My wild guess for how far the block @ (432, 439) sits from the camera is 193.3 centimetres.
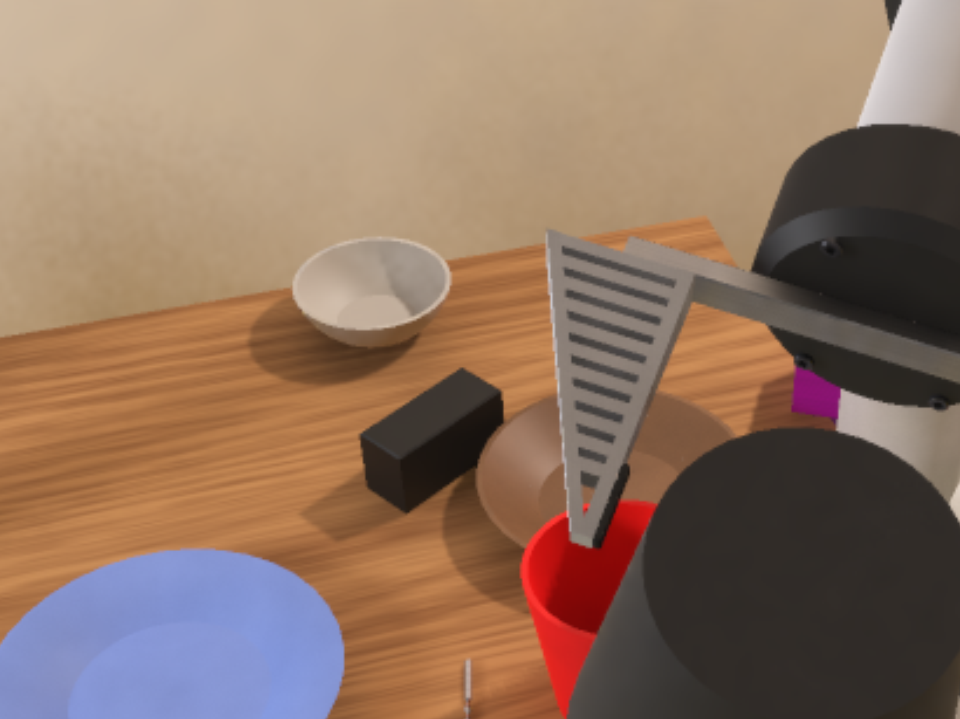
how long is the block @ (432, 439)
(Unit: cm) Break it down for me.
Depth: about 88.4 cm
Edges: (368, 483), (502, 394)
Span in pixels = sqrt((502 - 368)^2 + (483 - 394)^2) = 161 px
Focal length: about 1670 px
Physical span = depth * span in pixels / focal length = 88.4 * 161 / 1670 = 8.5 cm
